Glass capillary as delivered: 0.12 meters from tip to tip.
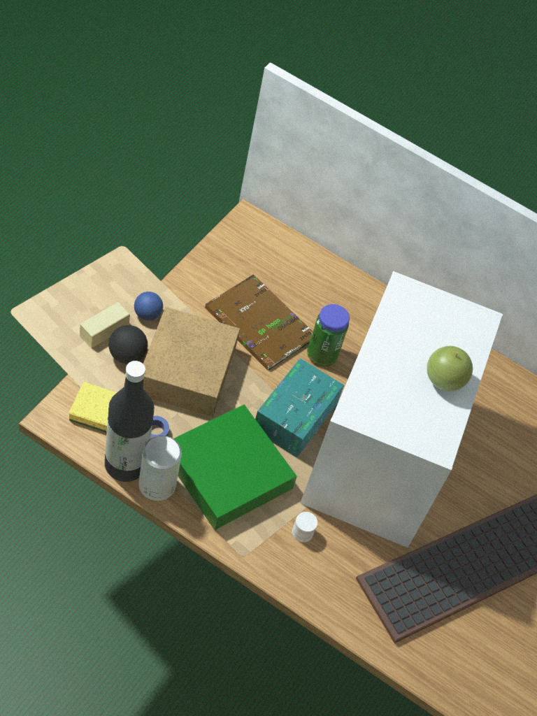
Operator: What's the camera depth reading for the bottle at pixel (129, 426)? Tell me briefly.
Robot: Looks like 1.92 meters.
